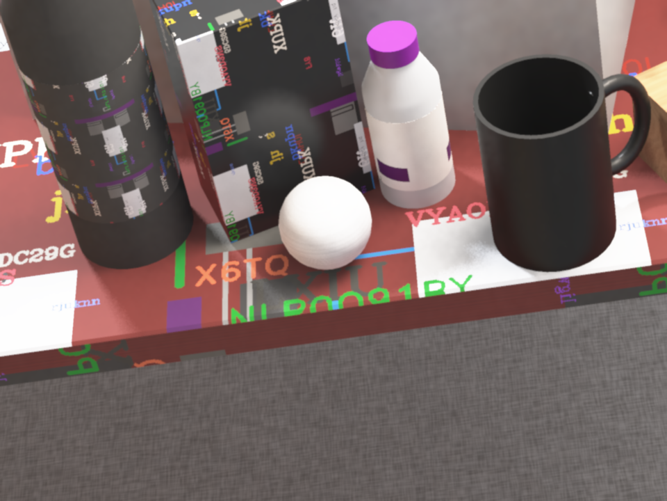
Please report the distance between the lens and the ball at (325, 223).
Its depth is about 1219 millimeters.
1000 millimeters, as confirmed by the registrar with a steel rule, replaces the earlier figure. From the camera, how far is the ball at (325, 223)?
From what you told me, 1000 millimeters.
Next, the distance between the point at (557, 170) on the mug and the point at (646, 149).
Straight line: 101 millimeters.
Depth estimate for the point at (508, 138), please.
952 millimeters from the camera.
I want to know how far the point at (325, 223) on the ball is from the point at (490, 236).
It comes to 89 millimeters.
